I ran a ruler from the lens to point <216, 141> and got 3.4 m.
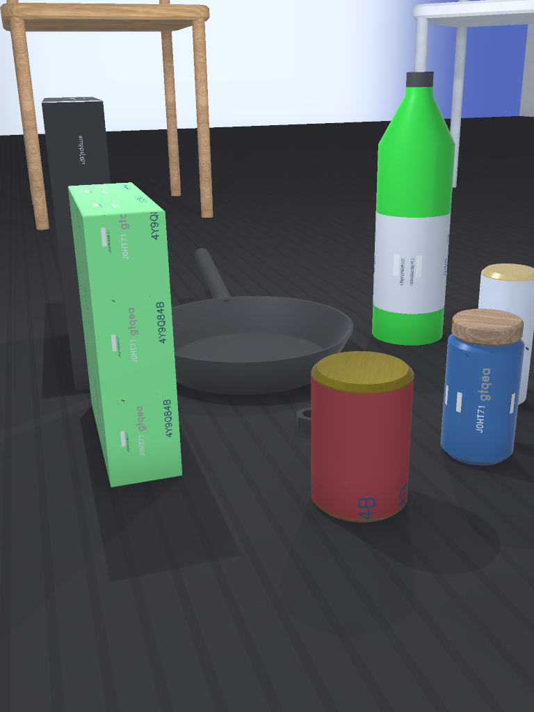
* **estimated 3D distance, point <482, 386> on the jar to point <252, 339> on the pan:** 0.33 m.
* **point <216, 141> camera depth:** 3.4 m.
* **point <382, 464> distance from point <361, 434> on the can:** 0.025 m.
